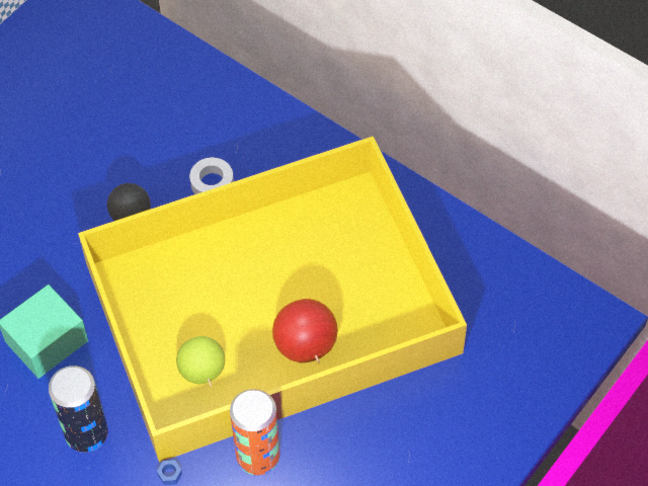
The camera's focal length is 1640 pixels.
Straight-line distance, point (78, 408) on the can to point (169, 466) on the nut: 0.15m.
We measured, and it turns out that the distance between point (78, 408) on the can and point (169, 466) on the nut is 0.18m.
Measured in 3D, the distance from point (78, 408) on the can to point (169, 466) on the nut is 0.18m.
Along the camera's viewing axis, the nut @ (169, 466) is 2.33m out.
